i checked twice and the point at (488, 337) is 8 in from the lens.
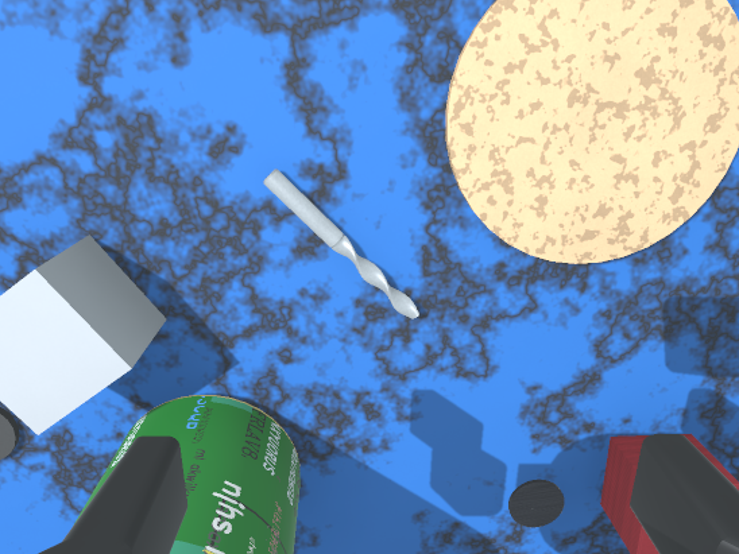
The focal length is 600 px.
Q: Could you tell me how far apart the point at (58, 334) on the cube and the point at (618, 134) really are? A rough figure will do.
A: 7 in
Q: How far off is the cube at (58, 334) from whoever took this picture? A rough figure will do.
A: 6 in from the camera.
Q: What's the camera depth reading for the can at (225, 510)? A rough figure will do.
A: Depth: 6 in.
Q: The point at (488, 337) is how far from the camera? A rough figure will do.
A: The camera is 8 in from the point at (488, 337).
